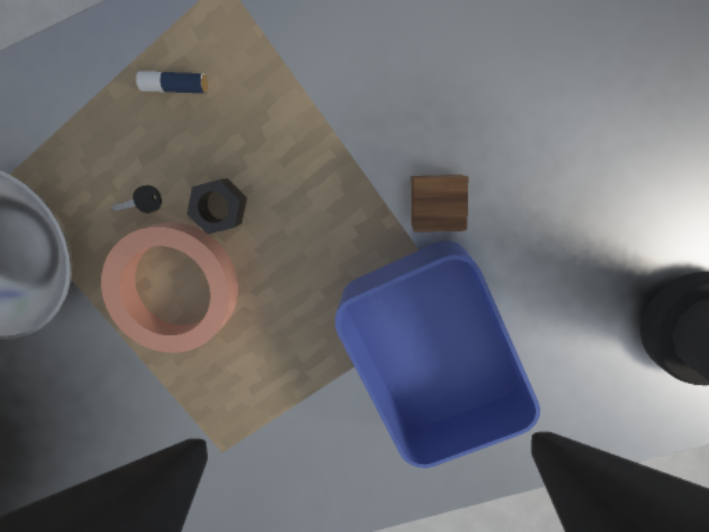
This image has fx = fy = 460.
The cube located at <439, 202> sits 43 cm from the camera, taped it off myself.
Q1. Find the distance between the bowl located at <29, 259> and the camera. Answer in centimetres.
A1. The depth at the bowl located at <29, 259> is 52 cm.

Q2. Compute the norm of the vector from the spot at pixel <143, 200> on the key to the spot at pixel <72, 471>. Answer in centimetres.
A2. Measured point to point, the spot at pixel <143, 200> on the key and the spot at pixel <72, 471> are 37 cm apart.

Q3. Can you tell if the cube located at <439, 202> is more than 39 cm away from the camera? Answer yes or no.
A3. Yes.

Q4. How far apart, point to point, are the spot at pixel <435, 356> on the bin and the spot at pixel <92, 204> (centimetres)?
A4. The distance from the spot at pixel <435, 356> on the bin to the spot at pixel <92, 204> is 41 cm.

